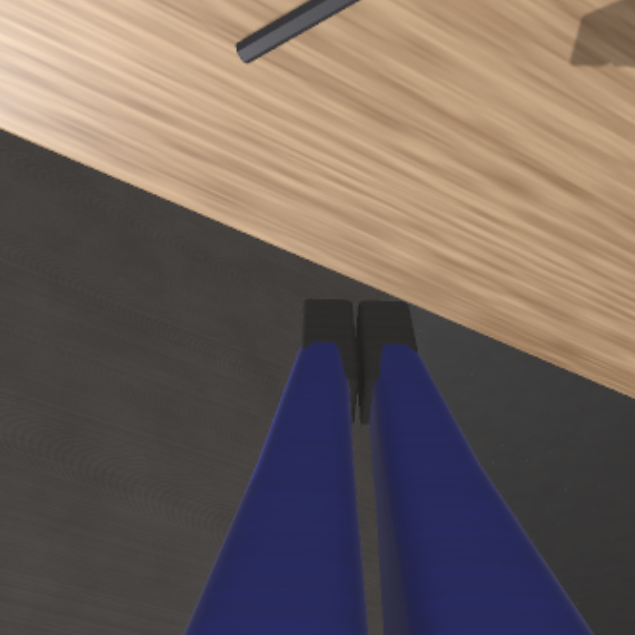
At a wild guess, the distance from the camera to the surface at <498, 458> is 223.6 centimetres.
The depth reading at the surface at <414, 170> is 19.8 centimetres.
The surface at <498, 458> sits 183.6 centimetres from the camera.
